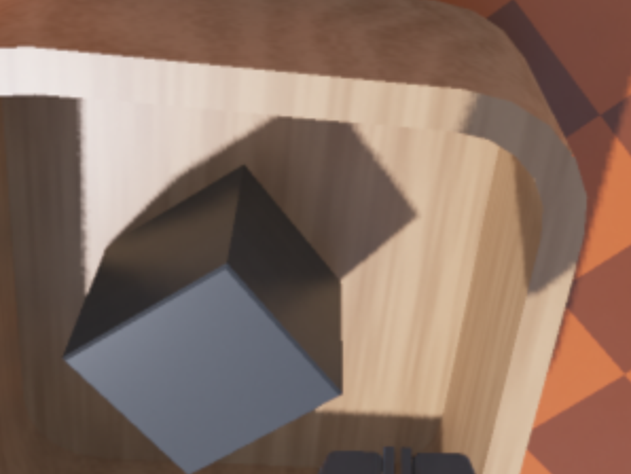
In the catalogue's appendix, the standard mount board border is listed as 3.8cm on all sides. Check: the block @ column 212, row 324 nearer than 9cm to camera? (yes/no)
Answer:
No
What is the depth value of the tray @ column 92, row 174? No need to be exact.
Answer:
15cm
